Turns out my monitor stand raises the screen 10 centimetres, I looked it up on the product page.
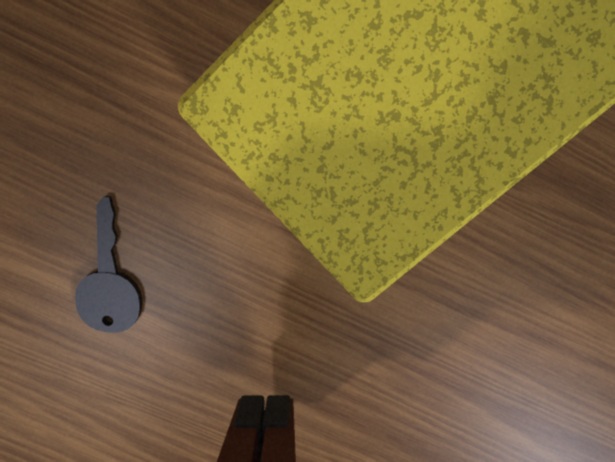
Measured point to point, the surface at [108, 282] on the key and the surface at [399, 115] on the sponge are 11 centimetres apart.
